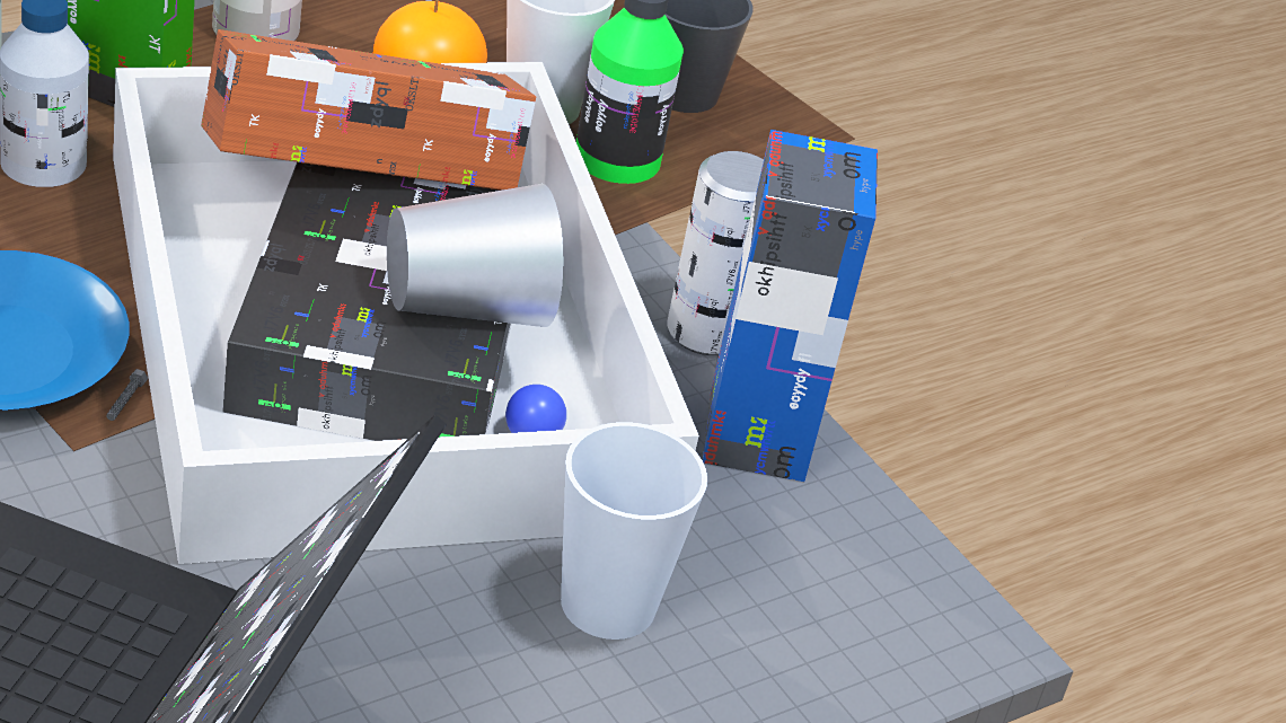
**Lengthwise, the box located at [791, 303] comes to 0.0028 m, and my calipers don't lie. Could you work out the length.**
That 0.0028 m doesn't fit this picture. I'd estimate 0.22 m.

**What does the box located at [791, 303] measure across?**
I'd put it at 0.07 m.

